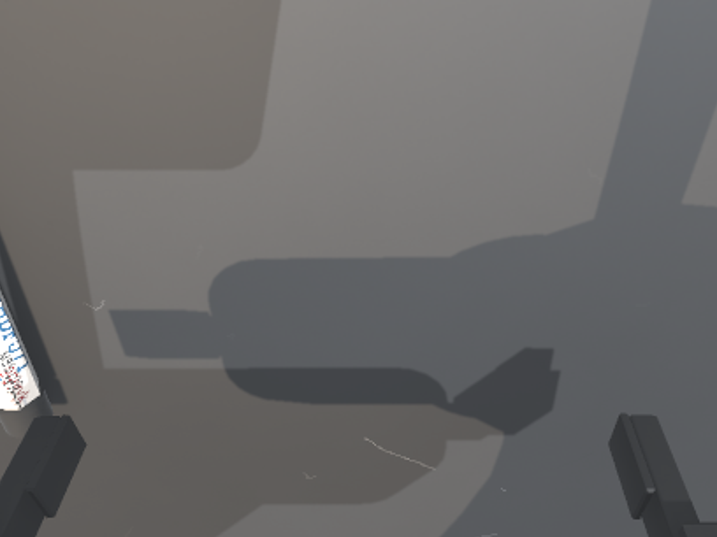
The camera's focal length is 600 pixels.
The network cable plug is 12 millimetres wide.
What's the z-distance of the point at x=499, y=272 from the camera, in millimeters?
Around 125 millimetres.
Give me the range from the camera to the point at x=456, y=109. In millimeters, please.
Around 103 millimetres.
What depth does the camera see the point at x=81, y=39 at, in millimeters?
Around 98 millimetres.
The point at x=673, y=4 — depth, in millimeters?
Around 90 millimetres.
